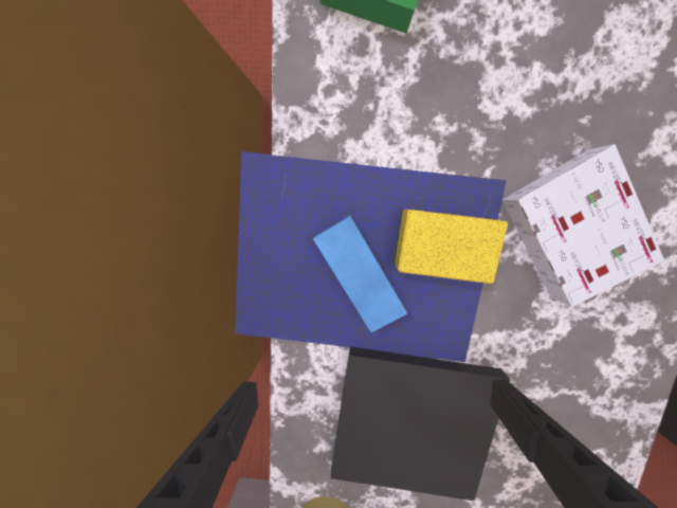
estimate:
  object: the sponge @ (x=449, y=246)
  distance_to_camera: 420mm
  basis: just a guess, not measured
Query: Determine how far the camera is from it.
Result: Approximately 310mm
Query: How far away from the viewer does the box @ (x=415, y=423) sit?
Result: Approximately 374mm
